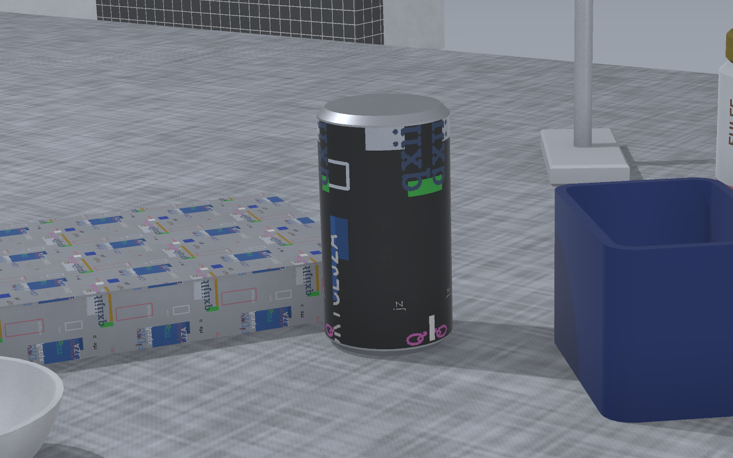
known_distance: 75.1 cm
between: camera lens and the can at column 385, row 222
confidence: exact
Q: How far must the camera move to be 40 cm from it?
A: It works out to 35.1 cm.
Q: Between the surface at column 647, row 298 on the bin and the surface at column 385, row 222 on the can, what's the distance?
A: 14.3 cm
